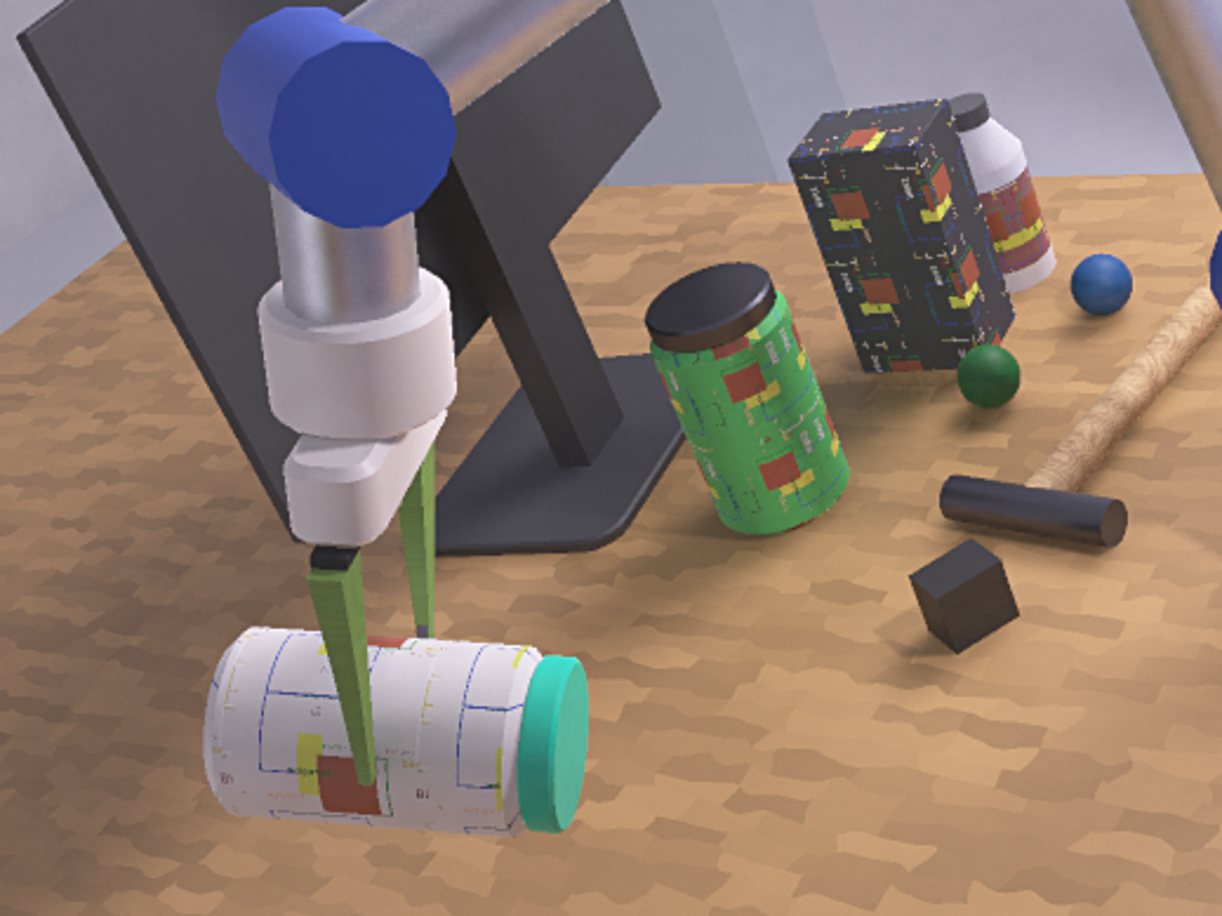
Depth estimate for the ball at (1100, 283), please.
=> 1.34 meters
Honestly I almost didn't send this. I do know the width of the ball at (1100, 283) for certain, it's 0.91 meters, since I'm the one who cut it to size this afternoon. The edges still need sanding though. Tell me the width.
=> That 0.91 meters doesn't fit this picture. I'd estimate 0.04 meters.
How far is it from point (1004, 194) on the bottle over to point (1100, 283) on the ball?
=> 0.1 meters
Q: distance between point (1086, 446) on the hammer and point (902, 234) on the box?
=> 0.2 meters
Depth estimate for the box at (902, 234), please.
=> 1.32 meters
